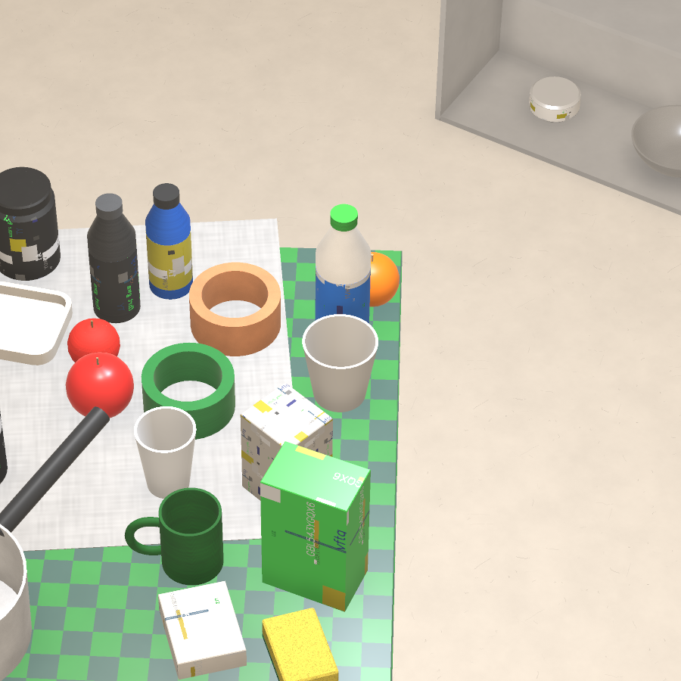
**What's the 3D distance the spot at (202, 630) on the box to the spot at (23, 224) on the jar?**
Measured in 3D, the distance from the spot at (202, 630) on the box to the spot at (23, 224) on the jar is 0.57 meters.

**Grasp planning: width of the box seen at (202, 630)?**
Measured across, the box seen at (202, 630) comes to 0.07 meters.

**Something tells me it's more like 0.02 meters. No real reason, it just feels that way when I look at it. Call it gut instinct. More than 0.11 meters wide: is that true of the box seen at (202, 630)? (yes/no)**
no

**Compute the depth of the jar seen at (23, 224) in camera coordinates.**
The z-distance from the camera to the jar seen at (23, 224) is 2.78 meters.

